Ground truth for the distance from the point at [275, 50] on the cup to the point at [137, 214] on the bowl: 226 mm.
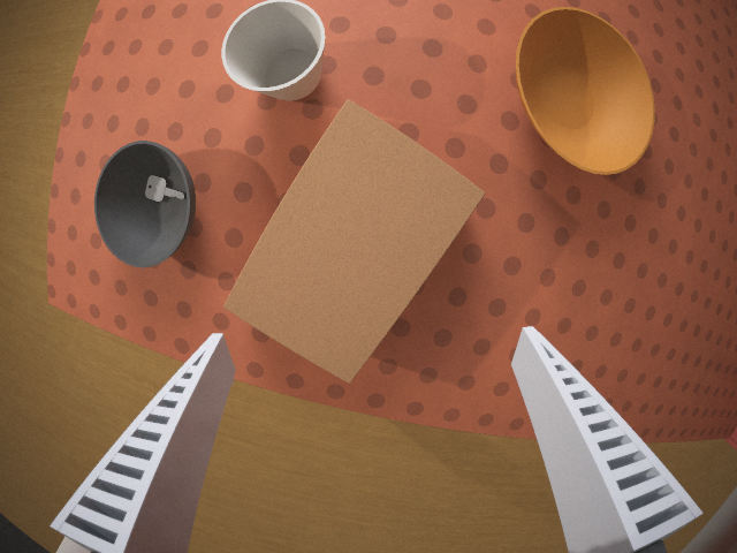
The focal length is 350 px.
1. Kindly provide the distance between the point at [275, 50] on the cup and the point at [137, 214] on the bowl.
I get 226 mm.
